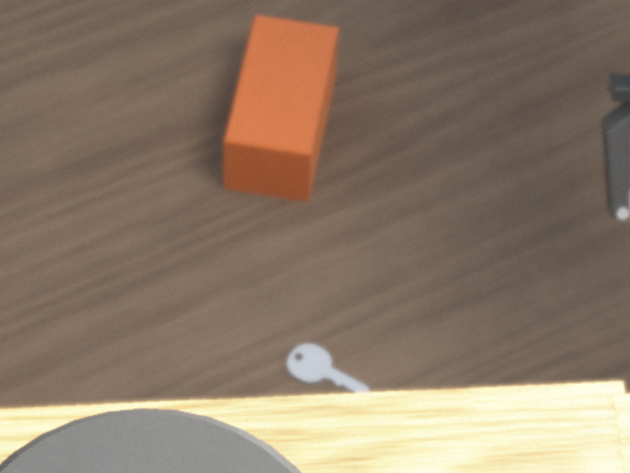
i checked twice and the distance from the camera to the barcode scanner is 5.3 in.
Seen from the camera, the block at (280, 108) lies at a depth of 47.5 in.
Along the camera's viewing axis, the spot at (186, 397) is 45.9 in out.
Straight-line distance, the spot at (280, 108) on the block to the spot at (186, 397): 5.7 in.
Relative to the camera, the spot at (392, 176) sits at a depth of 48.7 in.
